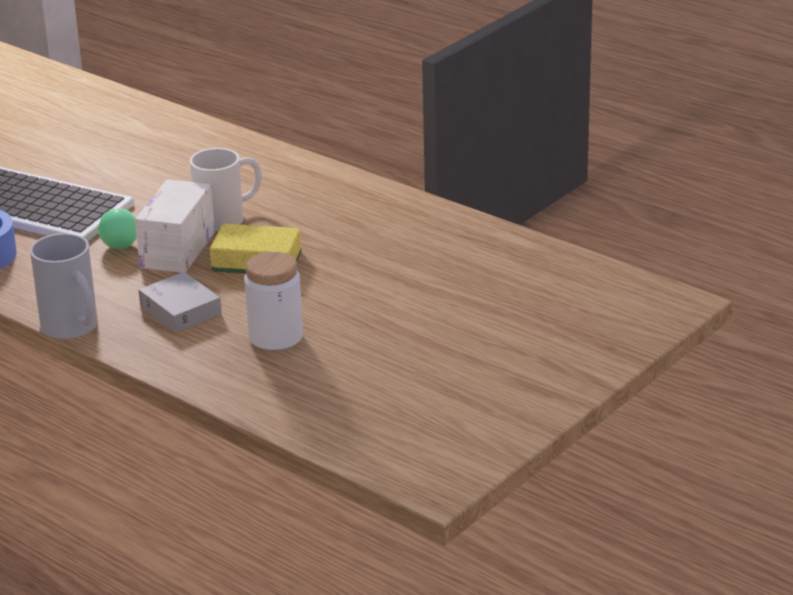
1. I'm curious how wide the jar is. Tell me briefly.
The jar measures 0.07 m across.
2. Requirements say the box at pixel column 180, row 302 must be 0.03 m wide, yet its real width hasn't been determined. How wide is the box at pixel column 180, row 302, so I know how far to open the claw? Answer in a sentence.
Width-wise, the box at pixel column 180, row 302 comes in at 0.08 m.
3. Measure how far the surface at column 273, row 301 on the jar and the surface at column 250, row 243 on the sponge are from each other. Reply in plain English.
Straight-line distance, the surface at column 273, row 301 on the jar to the surface at column 250, row 243 on the sponge: 0.23 m.
